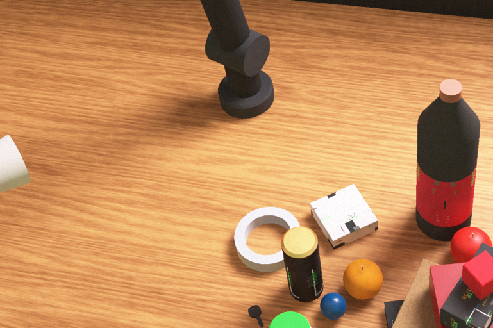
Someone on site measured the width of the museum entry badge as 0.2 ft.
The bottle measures 0.3 ft across.
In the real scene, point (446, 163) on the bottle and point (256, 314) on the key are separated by 1.2 ft, point to point.
